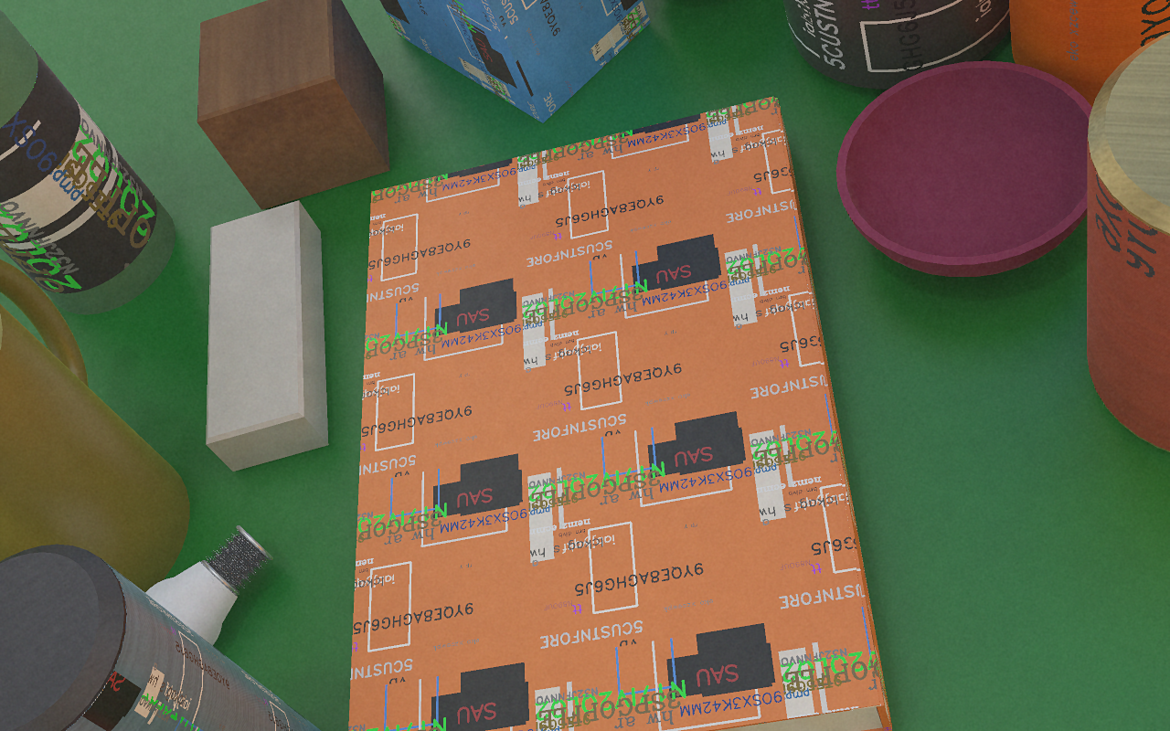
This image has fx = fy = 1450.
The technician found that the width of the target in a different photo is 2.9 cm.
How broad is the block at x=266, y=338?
Around 4.1 cm.
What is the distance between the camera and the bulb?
Around 46.7 cm.
